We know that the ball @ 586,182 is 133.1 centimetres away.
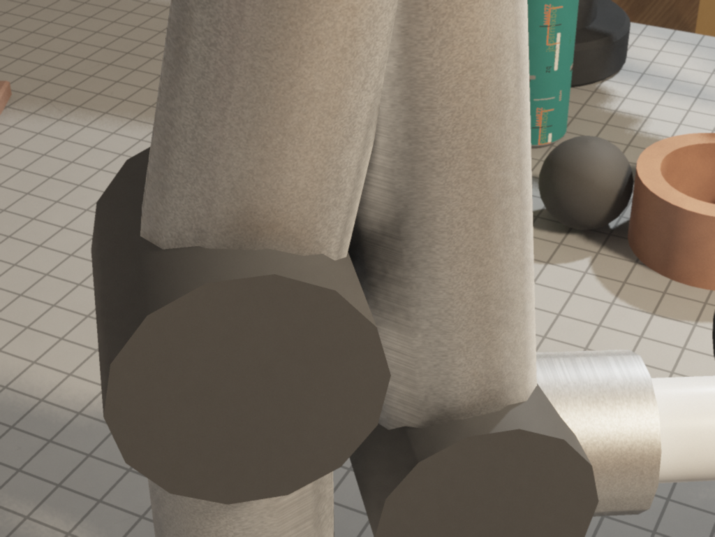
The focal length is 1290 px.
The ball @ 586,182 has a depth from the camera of 133.1 centimetres.
